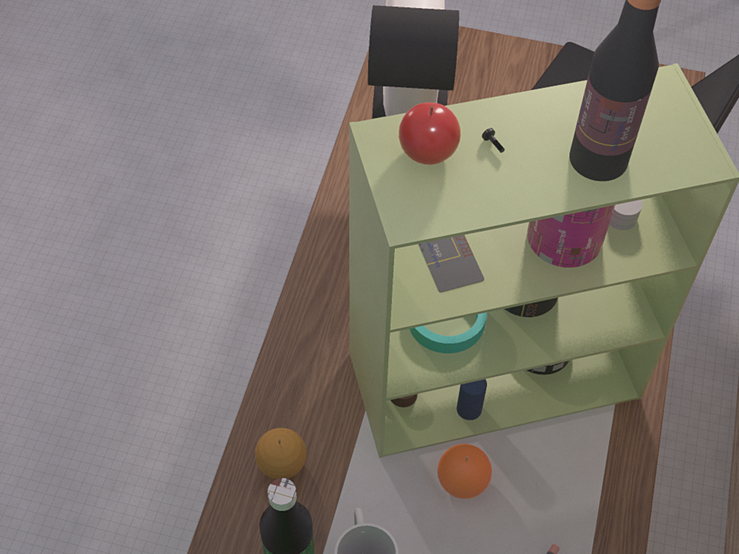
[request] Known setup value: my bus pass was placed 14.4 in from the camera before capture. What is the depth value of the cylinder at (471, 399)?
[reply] Roughly 57.4 in from the viewpoint.
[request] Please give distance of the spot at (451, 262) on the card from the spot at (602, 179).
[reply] Estimated: 8.3 in.
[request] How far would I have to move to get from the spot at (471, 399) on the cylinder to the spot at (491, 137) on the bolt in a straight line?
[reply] Just about 16.8 in.
